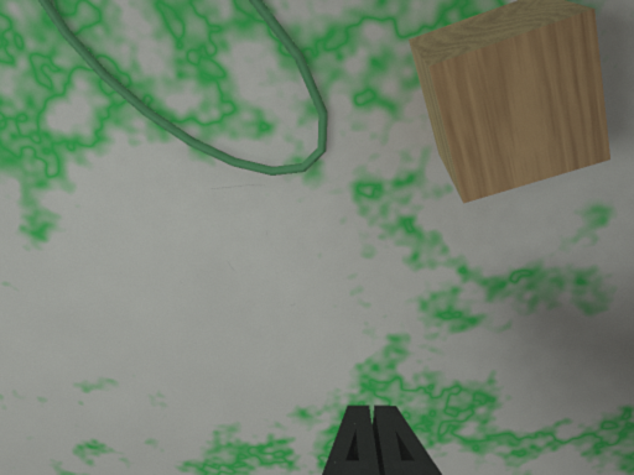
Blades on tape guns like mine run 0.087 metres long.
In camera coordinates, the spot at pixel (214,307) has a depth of 0.214 metres.
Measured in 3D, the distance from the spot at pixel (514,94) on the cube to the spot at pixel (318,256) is 0.093 metres.
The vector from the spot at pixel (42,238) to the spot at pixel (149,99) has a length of 0.069 metres.
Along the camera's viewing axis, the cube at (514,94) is 0.134 metres out.
